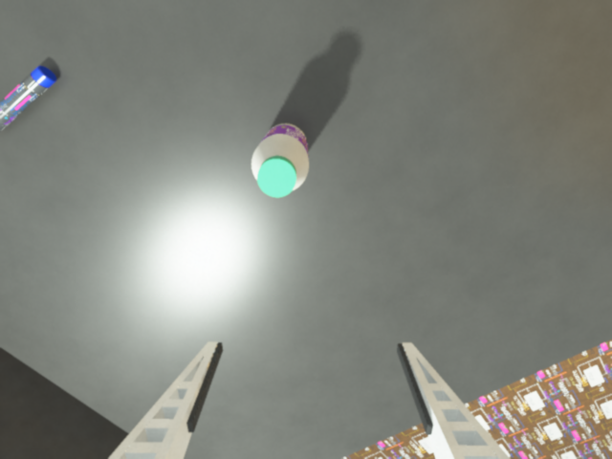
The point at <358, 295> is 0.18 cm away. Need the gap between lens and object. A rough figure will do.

Roughly 46 cm. The 0.18 cm figure must have the wrong number or unit.

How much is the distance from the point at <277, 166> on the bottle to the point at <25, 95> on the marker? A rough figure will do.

About 30 cm, straight-line.

